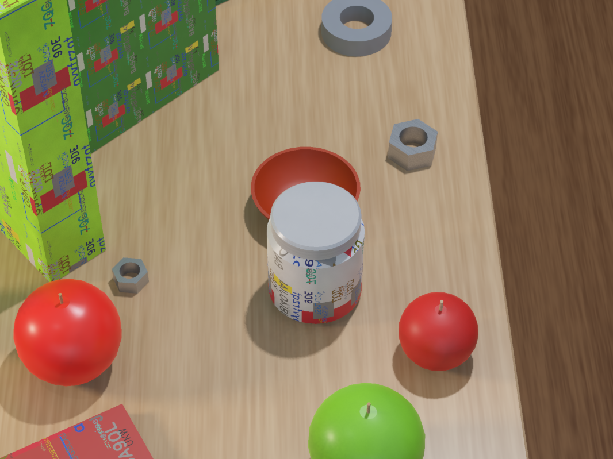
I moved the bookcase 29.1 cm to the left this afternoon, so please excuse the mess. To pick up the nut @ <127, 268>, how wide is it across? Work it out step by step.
Depth ≈ 123.2 cm
Edge pixels: (112, 275), (148, 275)
Size in pixels = 148 - 112 = 36 px
Focal length ≈ 1520 px
True size = depth * size in pixels / focal length = 123.2 * 36 / 1520 = 2.9 cm
